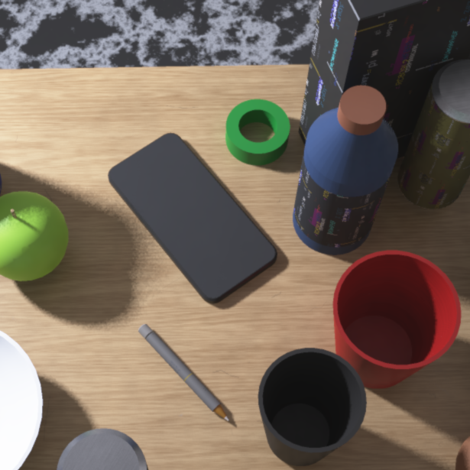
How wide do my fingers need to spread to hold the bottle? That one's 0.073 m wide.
Based on your figure, 0.073 m.

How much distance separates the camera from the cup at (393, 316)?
0.825 m from the camera.

